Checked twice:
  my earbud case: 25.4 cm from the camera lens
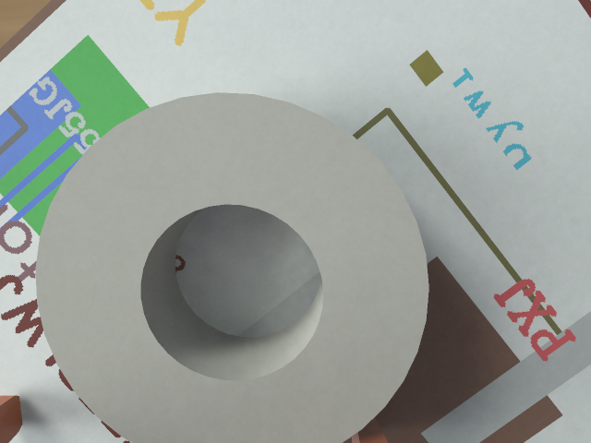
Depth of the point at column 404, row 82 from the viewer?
Approx. 8.9 cm
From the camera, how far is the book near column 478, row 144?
Approx. 9 cm
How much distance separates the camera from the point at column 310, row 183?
Approx. 7.4 cm
